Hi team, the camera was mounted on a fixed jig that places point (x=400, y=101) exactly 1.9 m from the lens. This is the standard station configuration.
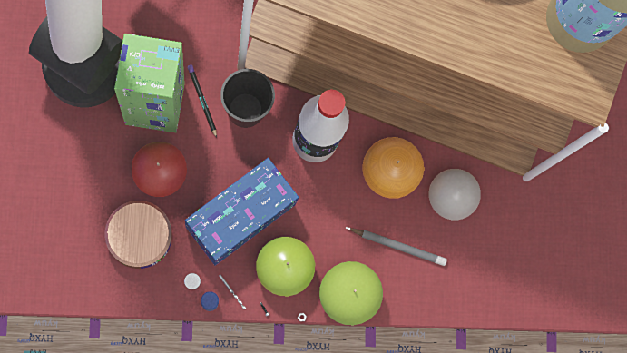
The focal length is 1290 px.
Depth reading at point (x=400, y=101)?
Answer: 1.9 m
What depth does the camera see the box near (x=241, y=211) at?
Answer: 1.78 m
